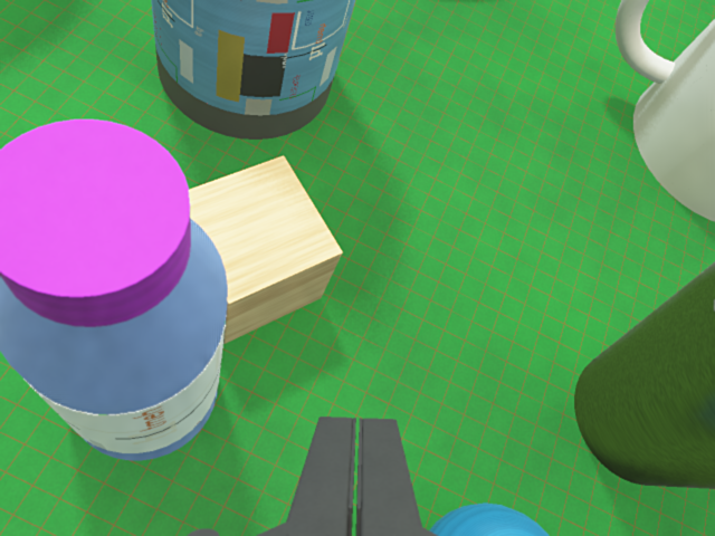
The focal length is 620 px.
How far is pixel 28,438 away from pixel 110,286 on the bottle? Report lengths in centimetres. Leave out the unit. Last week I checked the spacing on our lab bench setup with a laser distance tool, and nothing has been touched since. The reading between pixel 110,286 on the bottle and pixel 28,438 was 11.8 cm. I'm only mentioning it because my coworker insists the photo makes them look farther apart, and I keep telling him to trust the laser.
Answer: 11.8
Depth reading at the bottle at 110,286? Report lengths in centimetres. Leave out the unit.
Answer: 8.8
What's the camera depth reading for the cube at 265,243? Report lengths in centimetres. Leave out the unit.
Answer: 18
